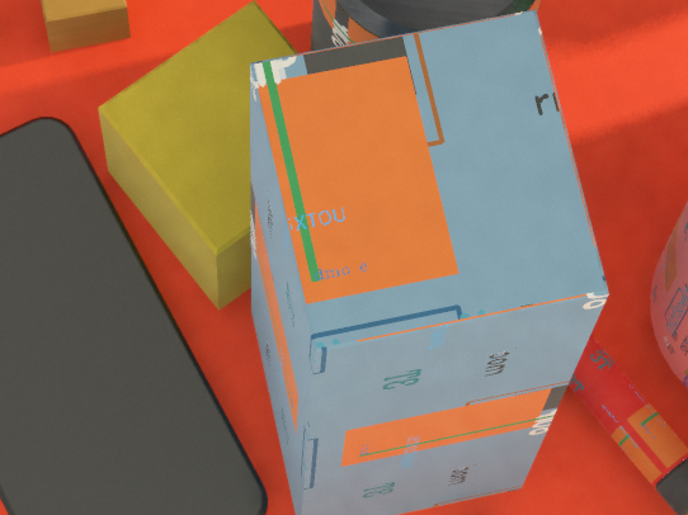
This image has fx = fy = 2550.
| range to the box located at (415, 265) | 593 mm |
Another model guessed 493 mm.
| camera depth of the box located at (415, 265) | 593 mm |
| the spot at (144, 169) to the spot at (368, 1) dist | 97 mm |
